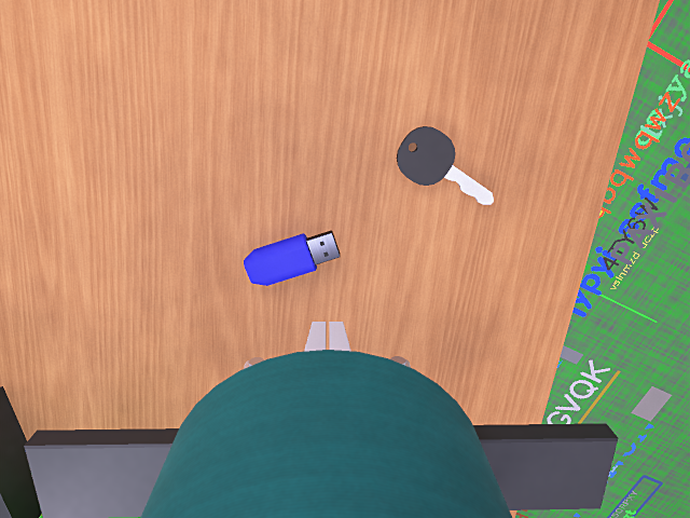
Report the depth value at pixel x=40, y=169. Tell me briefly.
Pixel x=40, y=169 is at a depth of 20.5 centimeters.

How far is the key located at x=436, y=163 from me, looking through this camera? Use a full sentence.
The key located at x=436, y=163 is at a depth of 20.6 centimeters.

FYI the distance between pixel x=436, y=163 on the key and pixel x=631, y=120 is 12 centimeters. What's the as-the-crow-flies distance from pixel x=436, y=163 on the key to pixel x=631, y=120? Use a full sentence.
In the real scene, pixel x=436, y=163 on the key and pixel x=631, y=120 are separated by 12 centimeters, point to point.

